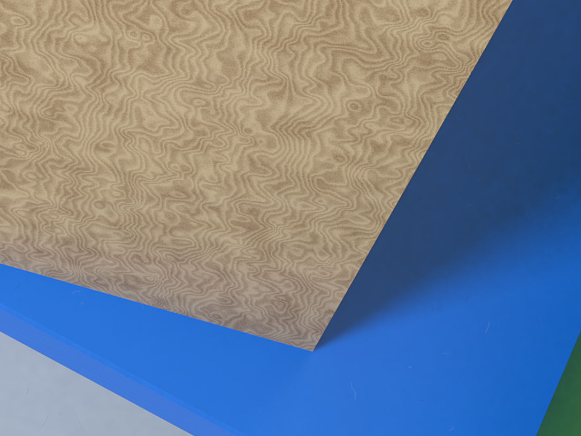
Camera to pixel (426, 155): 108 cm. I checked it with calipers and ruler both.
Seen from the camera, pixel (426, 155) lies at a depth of 108 cm.
